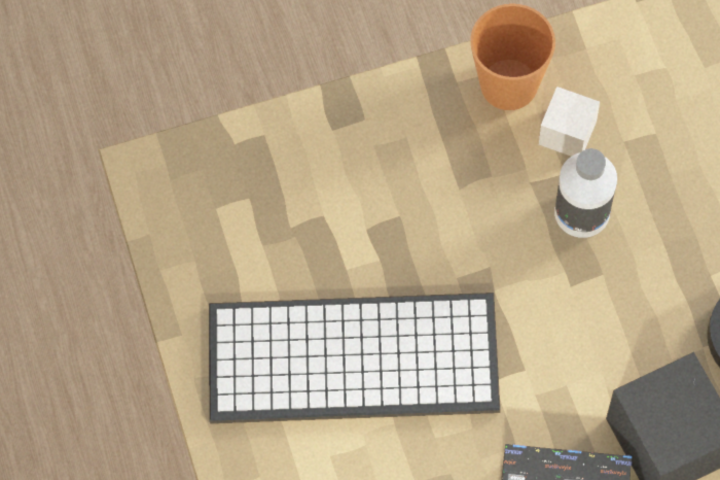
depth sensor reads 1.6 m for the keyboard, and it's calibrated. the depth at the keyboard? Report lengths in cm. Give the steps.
Distance from the camera ~ 160.0 cm (given)
So the depth is 160.0 cm.
